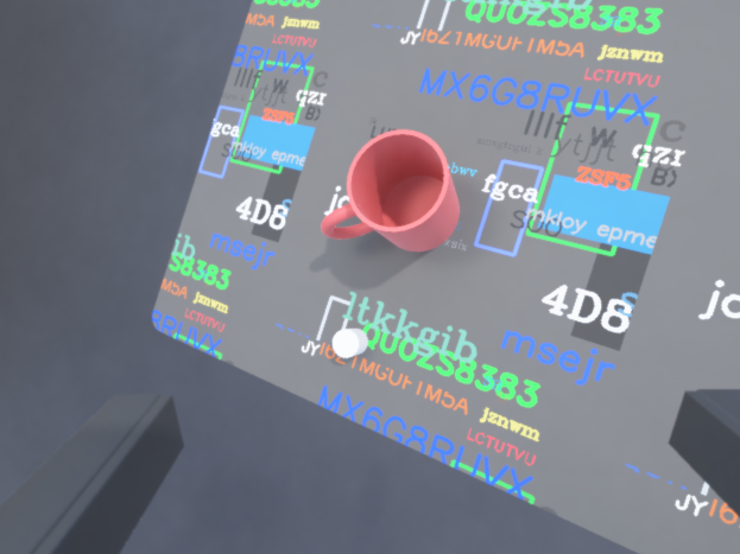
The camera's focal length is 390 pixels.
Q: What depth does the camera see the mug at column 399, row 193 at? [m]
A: The mug at column 399, row 193 sits about 0.336 metres away.
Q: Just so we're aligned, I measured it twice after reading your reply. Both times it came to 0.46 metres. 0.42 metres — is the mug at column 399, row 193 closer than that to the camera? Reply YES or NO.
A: NO
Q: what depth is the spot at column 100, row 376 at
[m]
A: 0.582 metres.
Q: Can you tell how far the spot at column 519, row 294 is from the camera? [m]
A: The depth is 0.414 metres.
